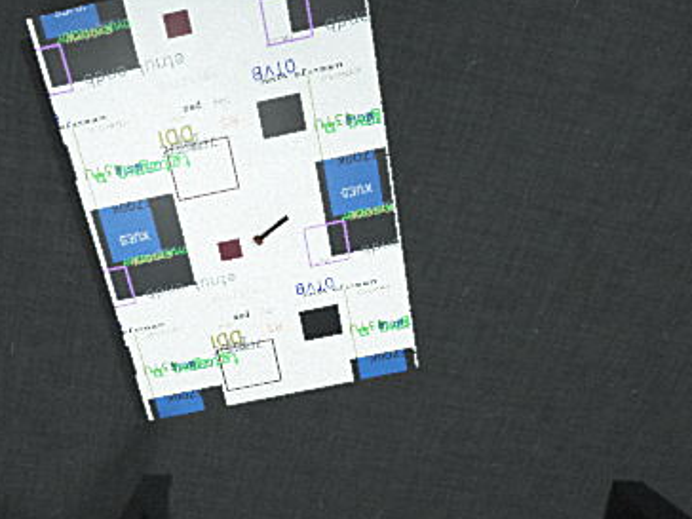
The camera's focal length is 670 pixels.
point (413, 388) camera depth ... 16.8 in
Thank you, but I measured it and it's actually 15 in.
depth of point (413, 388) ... 15 in
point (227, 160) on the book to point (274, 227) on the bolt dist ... 1.5 in
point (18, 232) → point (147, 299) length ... 2.9 in
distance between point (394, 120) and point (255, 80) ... 2.9 in
